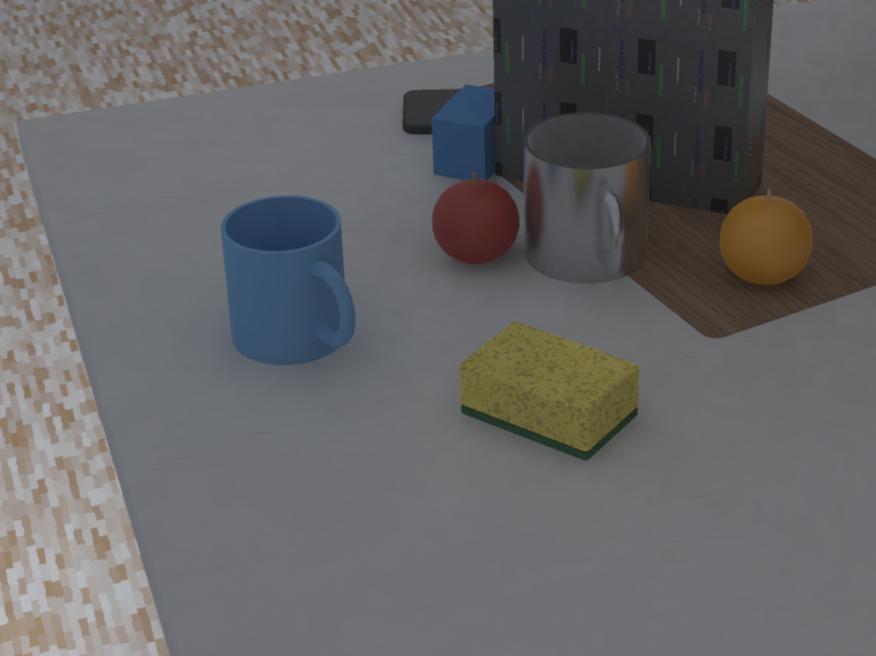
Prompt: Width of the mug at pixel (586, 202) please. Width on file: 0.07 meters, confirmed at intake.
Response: 0.07 meters

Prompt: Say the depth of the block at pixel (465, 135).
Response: 1.21 meters

